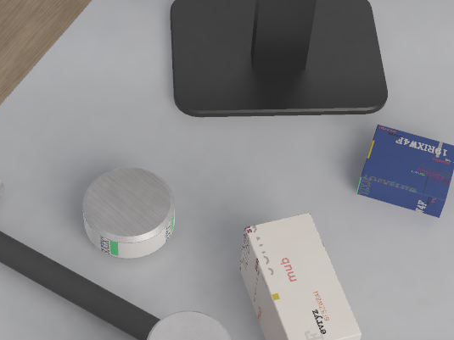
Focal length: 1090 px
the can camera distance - 99.3 cm
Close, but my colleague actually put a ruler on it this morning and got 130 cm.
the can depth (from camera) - 130 cm
